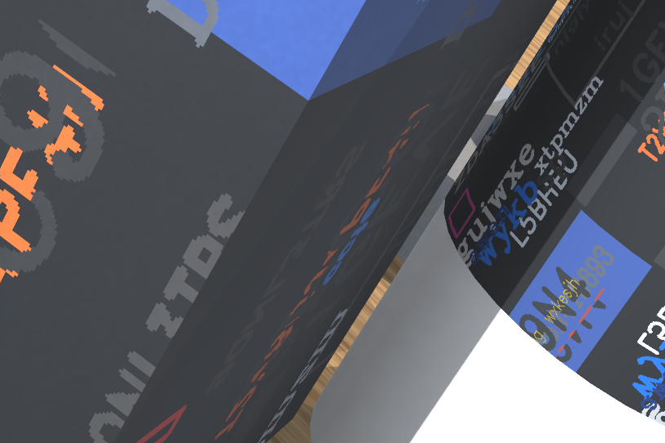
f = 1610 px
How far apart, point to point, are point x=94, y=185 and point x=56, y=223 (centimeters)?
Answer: 0.5 cm.
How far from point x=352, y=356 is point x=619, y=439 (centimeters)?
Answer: 4.6 cm.
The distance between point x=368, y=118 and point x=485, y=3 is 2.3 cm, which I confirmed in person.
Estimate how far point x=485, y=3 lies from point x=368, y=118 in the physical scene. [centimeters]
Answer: 2.3 cm.
